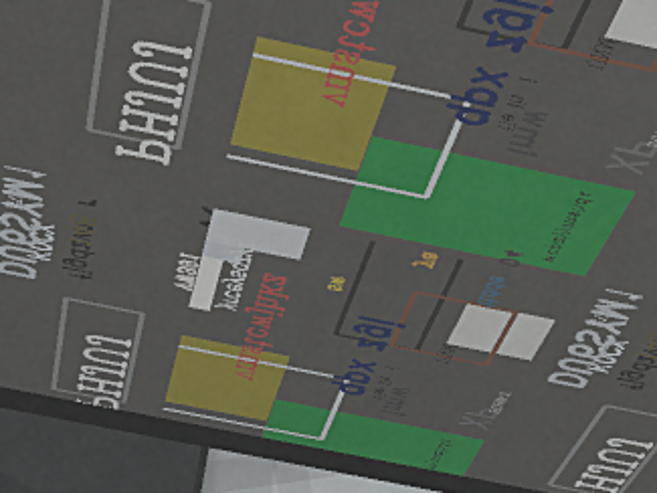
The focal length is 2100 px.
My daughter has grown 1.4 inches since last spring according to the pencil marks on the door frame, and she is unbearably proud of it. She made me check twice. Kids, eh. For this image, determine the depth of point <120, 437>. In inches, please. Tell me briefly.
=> Point <120, 437> has a depth from the camera of 19.9 inches.
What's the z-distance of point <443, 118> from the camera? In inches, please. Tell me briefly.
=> The distance between the lens and point <443, 118> is 11.5 inches.
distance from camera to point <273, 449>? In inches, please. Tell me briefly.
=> The z-distance from the camera to point <273, 449> is 15.8 inches.
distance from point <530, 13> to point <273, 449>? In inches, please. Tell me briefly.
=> As the crow flies, point <530, 13> to point <273, 449> is 6.1 inches.
